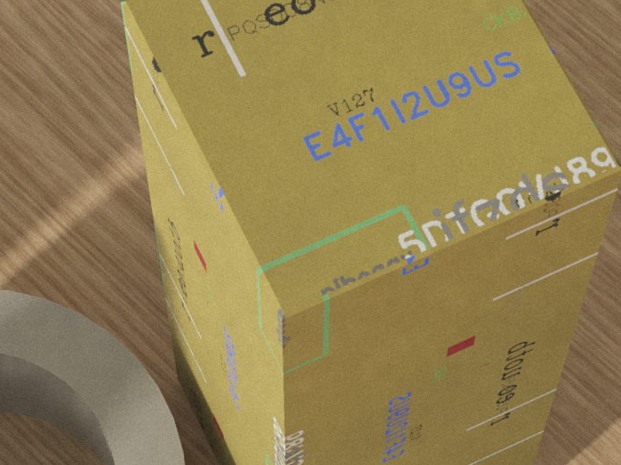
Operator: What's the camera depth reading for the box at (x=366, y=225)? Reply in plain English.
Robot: About 41 cm from the camera.
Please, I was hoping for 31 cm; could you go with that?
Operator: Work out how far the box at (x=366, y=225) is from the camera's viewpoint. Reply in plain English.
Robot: The box at (x=366, y=225) sits about 41 cm away.
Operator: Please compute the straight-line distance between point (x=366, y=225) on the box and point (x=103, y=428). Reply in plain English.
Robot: 17.7 cm or so.
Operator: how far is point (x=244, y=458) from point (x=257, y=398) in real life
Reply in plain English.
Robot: Just about 7.1 cm.
